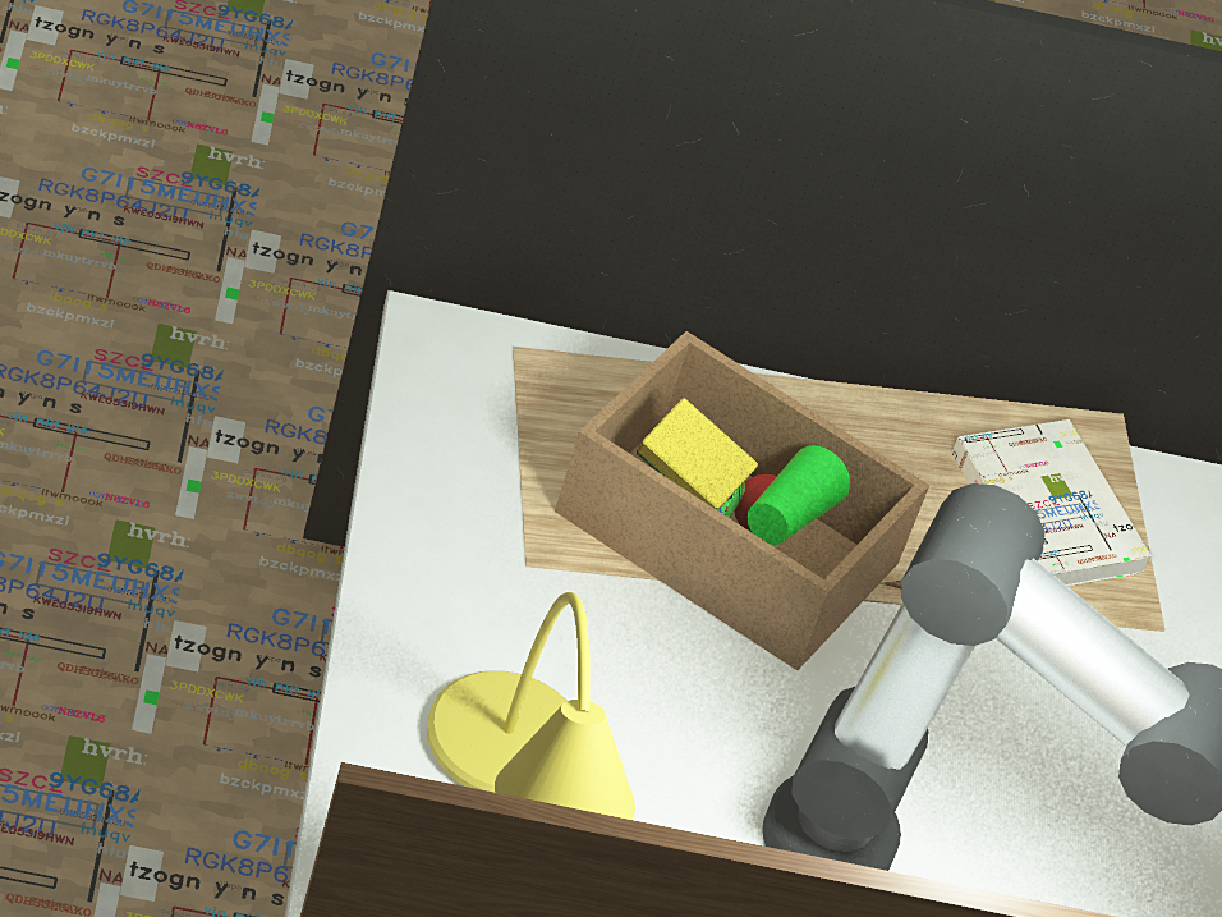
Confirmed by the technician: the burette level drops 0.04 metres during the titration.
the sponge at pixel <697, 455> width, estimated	0.07 metres.
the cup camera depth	4.09 metres.
